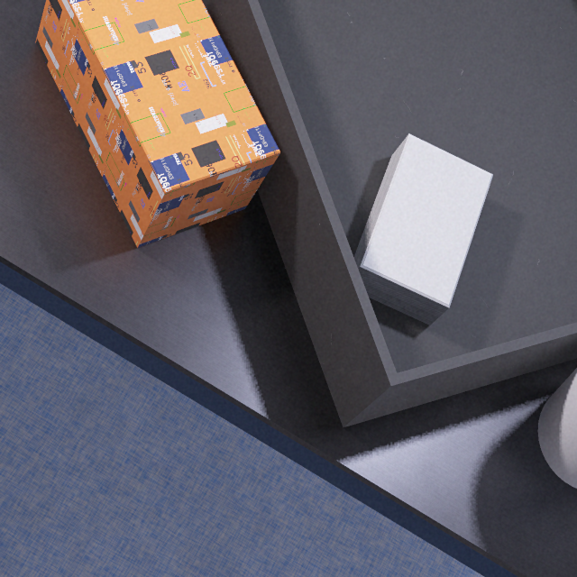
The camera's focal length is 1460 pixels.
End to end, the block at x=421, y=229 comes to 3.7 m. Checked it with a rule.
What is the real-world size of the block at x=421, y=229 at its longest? Roughly 3.7 in. The 3.7 m figure must have the wrong number or unit.
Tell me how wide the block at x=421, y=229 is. 2.2 in
